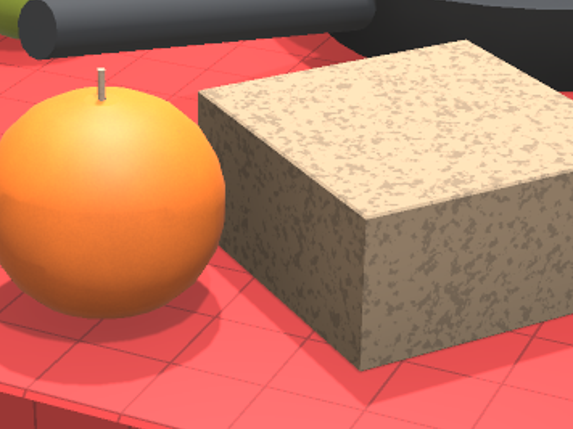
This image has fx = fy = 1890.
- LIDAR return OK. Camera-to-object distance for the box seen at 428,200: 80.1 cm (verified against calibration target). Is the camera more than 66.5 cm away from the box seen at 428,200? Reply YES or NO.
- YES
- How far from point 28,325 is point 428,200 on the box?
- It comes to 19.2 cm.
